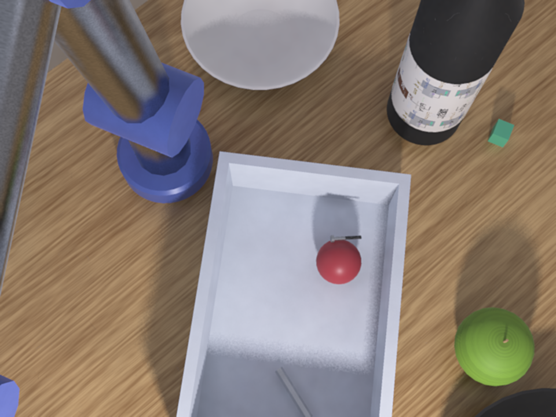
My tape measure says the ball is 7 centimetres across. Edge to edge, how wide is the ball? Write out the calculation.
Actual size = 7.0 cm (as stated)
There's nothing to calculate: the width is 7.0 cm.
